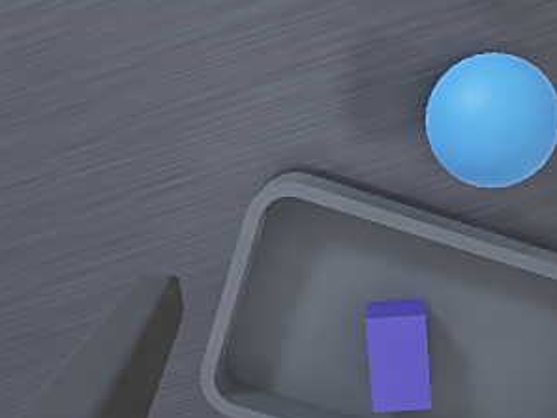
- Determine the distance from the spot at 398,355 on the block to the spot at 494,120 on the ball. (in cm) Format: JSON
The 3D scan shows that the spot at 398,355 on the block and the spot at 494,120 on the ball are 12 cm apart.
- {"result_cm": 12}
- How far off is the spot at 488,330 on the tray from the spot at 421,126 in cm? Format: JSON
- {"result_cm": 10.4}
